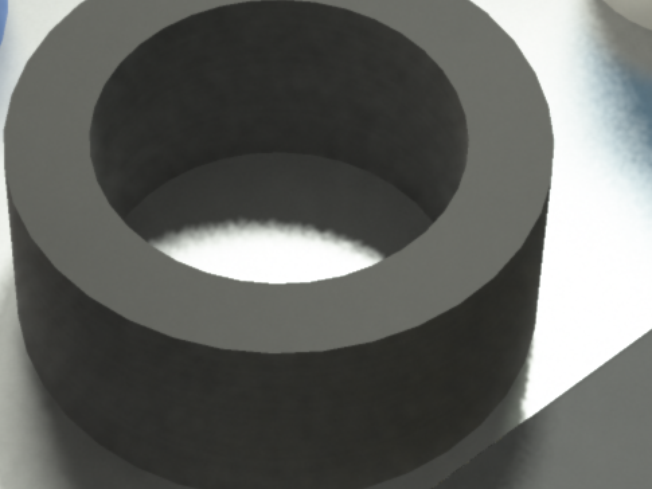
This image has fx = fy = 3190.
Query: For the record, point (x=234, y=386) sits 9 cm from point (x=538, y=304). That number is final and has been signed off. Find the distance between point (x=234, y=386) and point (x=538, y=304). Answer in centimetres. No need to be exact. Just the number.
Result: 9
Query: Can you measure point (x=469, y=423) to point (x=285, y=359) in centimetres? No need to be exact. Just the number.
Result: 6
